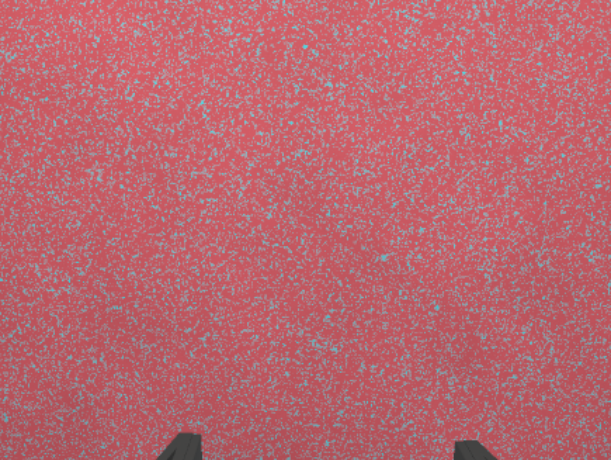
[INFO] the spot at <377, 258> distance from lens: 9.4 inches
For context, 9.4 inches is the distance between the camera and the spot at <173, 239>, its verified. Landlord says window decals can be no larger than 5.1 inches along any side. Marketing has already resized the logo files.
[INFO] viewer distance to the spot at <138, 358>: 9.8 inches
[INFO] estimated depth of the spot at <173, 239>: 9.4 inches
